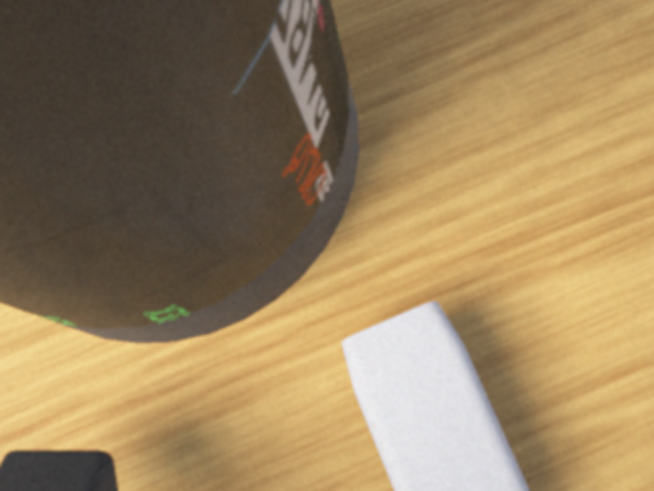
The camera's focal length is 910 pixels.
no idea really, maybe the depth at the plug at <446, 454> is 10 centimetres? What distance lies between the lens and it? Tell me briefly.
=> Around 10.4 centimetres.
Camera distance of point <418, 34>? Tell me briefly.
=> About 13.2 centimetres from the camera.
